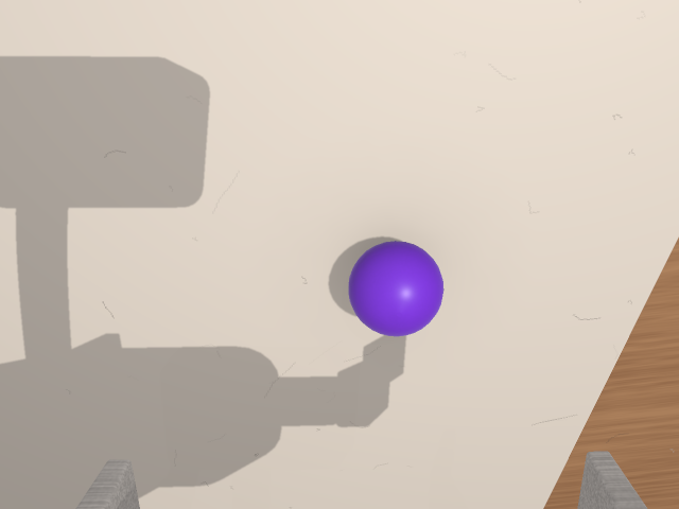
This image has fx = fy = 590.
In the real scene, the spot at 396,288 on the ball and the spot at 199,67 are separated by 3.7 inches, point to point.
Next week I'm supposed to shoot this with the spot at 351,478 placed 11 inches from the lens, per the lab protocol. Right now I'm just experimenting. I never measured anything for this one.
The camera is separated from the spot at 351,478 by 10.6 inches.
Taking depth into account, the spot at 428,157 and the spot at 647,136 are 3 inches apart.
